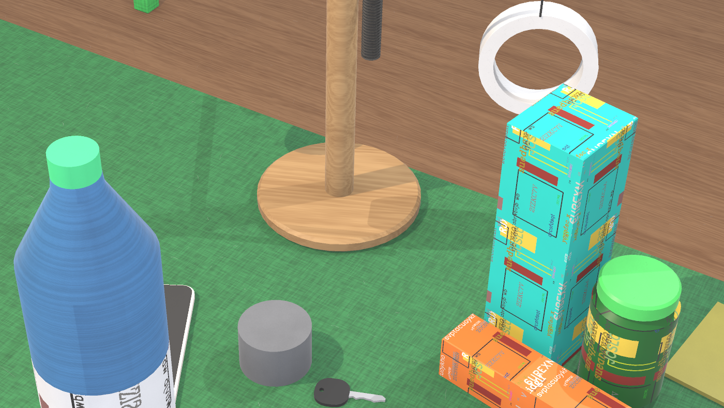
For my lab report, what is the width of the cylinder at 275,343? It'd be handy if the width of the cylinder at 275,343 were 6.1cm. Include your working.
Distance ≈ 100.4 cm
Opposite edges: (238, 343), (311, 343)
Size in the image = 311 − 238 = 73 px
Focal length ≈ 1280 px
Actual size = distance × size in the image ÷ focal length = 100.4 × 73 ÷ 1280 = 5.7 cm
